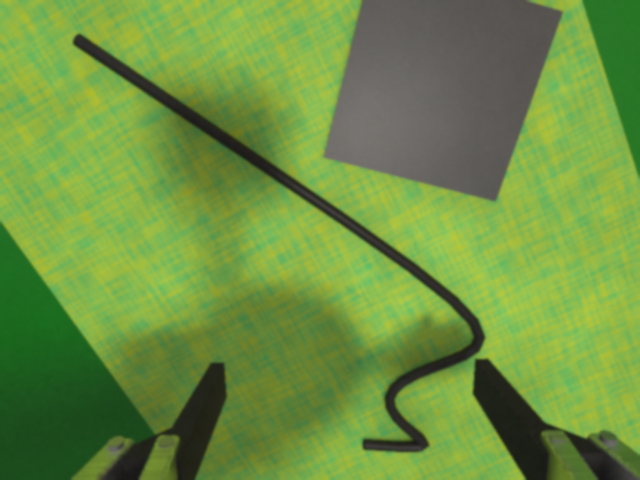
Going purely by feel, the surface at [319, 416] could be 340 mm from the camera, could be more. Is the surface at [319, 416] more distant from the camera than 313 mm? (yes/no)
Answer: No.
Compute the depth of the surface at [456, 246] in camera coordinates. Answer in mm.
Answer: Around 230 mm.
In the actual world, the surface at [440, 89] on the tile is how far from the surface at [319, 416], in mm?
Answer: Around 201 mm.
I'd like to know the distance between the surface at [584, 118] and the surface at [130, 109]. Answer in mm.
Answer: Around 234 mm.
